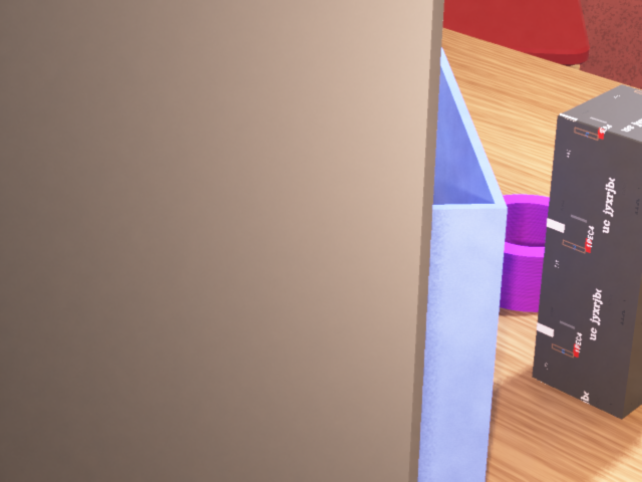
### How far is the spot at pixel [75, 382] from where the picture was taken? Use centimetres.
The spot at pixel [75, 382] sits about 57.7 centimetres away.

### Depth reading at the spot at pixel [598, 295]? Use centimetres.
It's roughly 94.1 centimetres from the lens.

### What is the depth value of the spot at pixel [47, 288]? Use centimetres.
That's 56.3 centimetres.

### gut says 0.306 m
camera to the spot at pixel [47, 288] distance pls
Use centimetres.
It's about 56.3 centimetres away.

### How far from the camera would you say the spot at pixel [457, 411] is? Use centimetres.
Its depth is about 81.2 centimetres.

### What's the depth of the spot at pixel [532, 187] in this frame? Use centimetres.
It's 128.5 centimetres away.

